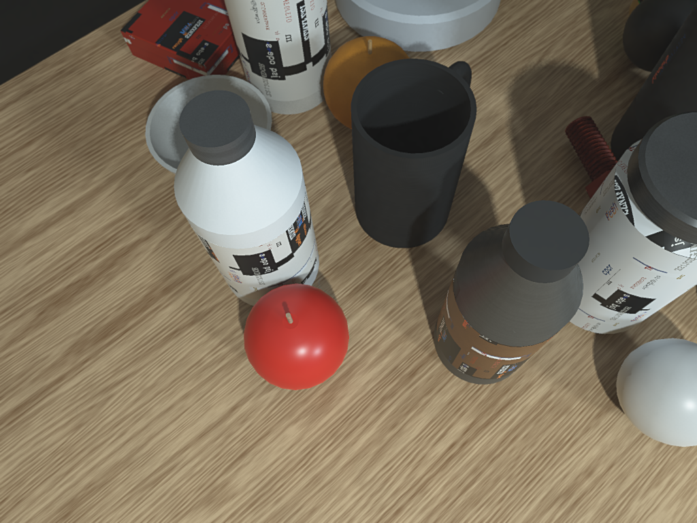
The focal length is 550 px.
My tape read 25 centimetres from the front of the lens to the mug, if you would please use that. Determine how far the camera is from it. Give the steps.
Distance ≈ 25.0 cm (your figure)
No estimate is needed, so the answer is 25.0 cm.
